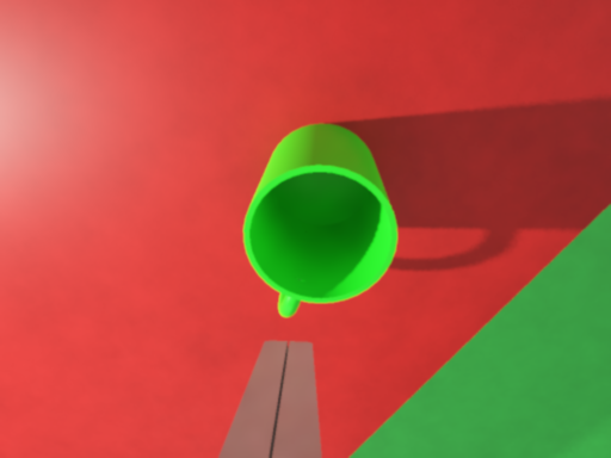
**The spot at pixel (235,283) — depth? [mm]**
~339 mm

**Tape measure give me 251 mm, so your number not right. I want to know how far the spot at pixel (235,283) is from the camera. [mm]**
251 mm

